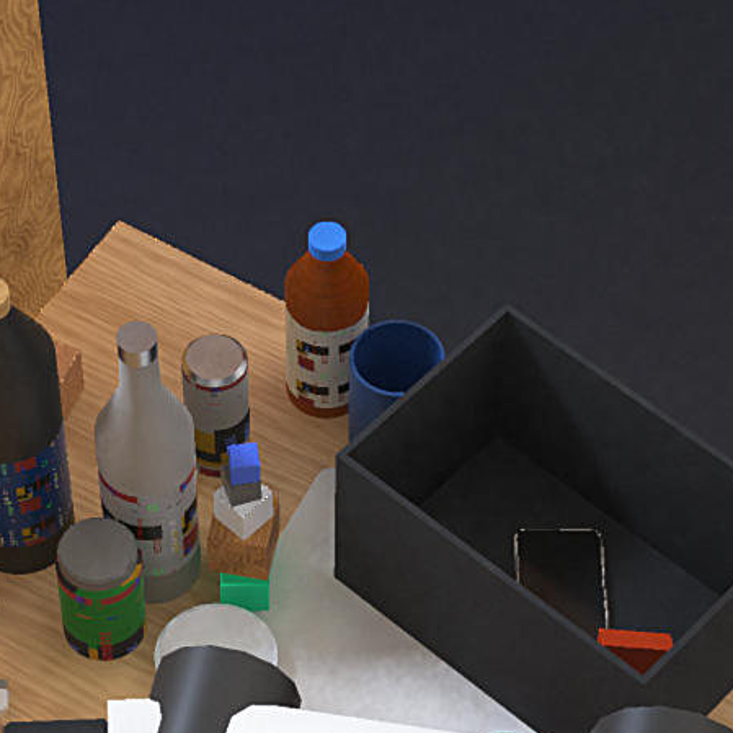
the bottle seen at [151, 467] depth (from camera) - 7 ft
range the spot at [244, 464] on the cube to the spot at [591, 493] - 1 ft
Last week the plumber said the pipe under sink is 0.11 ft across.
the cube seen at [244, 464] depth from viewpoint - 7 ft
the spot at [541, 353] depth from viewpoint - 8 ft
